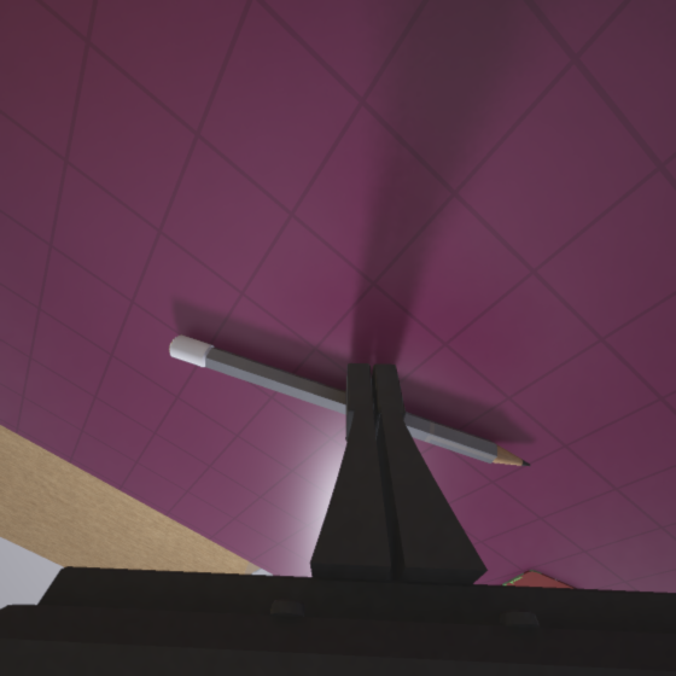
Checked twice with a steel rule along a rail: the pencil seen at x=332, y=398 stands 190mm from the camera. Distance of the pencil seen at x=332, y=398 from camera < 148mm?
No.
